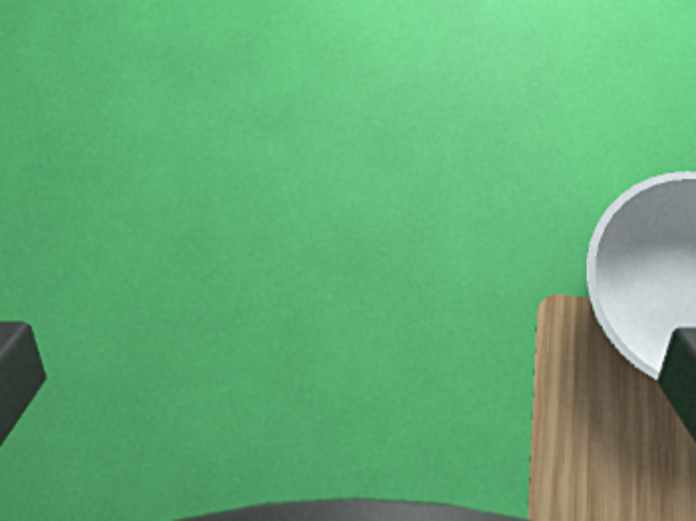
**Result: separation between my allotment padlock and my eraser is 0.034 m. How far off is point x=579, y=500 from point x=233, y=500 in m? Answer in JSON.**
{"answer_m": 0.124}

